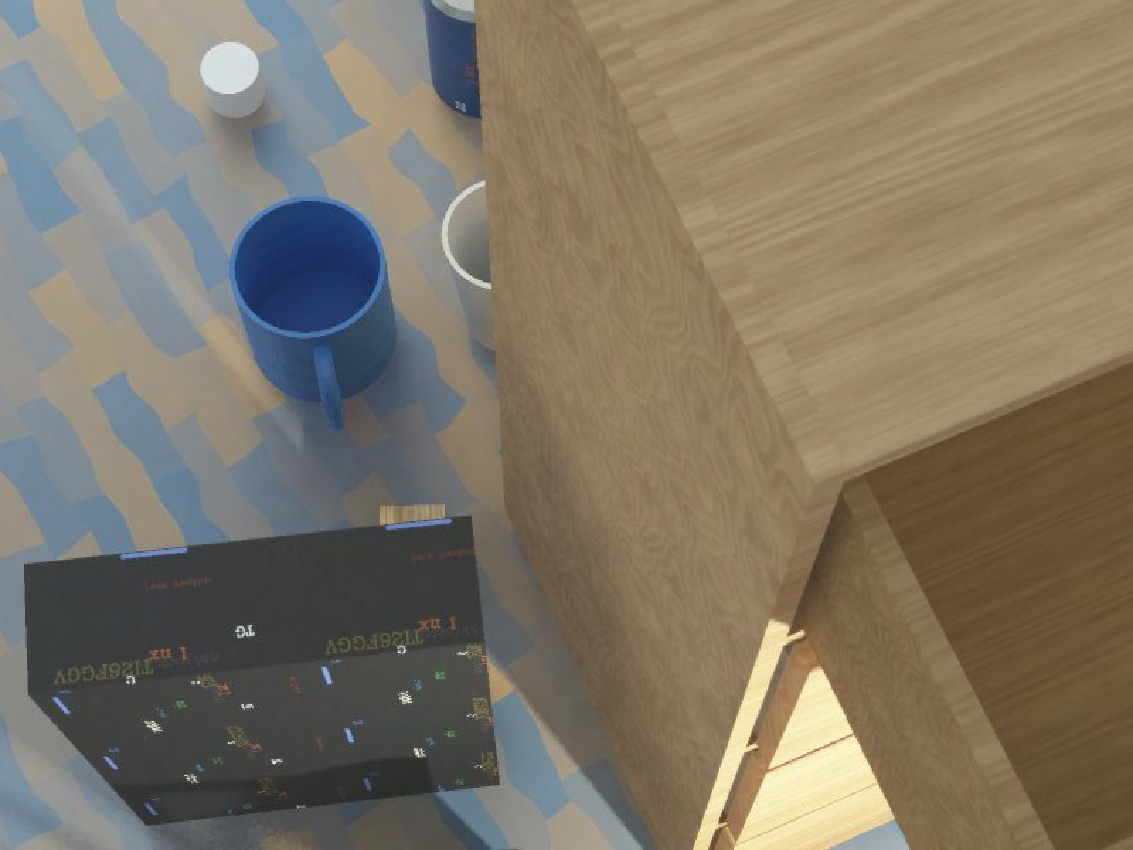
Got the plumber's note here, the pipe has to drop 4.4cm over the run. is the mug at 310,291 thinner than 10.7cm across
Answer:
yes
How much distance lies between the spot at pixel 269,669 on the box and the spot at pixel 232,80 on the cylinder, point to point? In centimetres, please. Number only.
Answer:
51.8
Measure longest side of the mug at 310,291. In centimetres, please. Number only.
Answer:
12.5
